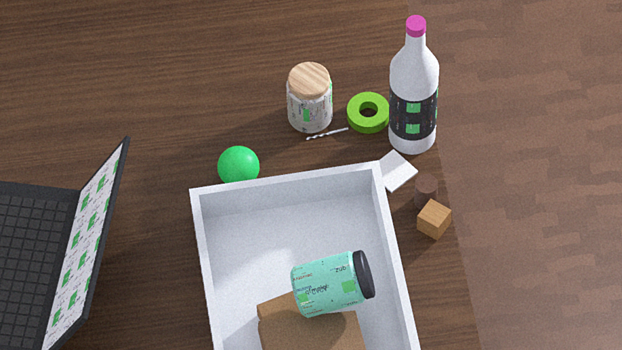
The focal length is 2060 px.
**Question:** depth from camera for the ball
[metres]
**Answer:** 3.24

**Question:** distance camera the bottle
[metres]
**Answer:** 3.17

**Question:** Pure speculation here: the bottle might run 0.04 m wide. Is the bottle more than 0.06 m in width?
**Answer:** Yes

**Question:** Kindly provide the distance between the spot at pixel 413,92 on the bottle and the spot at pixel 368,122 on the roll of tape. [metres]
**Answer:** 0.18

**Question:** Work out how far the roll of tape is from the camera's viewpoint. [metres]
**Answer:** 3.33

